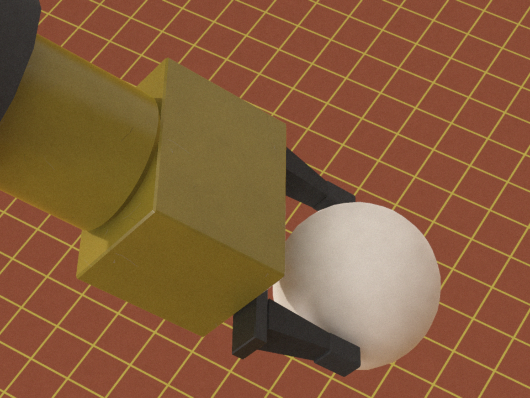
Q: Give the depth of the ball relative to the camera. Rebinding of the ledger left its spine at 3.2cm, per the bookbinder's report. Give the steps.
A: Actual size ≈ 6.5 cm
Endpoints: (298, 225), (427, 332)
Size in pixels = sqrt((427 - 298)^2 + (332 - 225)^2) = 168 px
Focal length ≈ 1470 px
Depth = focal length * actual size / size in pixels = 1470 * 6.5 / 168 = 56.9 cm
